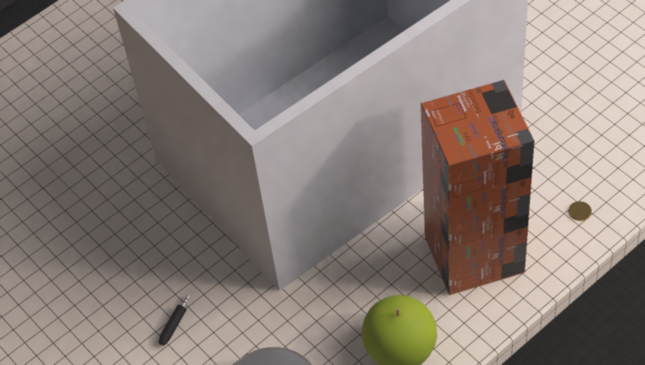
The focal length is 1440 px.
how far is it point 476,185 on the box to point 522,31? 19.9 centimeters.
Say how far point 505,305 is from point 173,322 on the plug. 29.9 centimeters.
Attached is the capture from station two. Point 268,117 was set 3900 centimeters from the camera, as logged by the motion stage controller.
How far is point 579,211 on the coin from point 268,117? 32 centimeters.
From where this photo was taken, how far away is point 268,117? 3900 centimeters can't be right. It looks like about 143 centimeters.
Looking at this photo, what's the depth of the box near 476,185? 117.1 centimeters.
